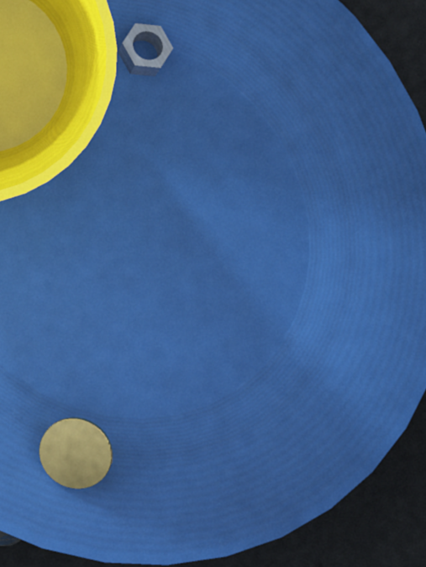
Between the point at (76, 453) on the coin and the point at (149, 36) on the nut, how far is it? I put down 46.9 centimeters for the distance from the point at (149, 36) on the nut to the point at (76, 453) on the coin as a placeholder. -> 15.9 centimeters
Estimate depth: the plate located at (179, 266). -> 64.6 centimeters
